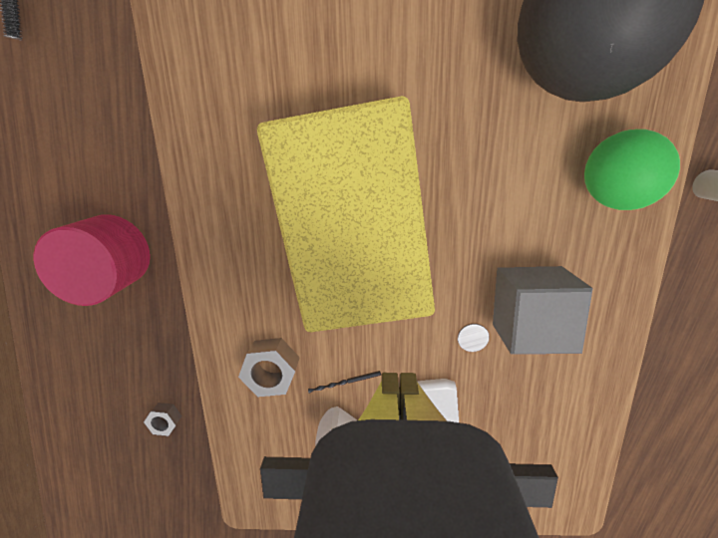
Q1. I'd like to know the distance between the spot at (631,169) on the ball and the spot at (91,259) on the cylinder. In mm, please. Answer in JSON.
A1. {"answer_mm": 273}

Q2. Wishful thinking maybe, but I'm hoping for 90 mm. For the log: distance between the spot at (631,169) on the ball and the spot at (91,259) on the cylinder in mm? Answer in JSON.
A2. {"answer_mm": 273}

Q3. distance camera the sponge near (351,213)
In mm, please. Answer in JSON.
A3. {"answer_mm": 197}

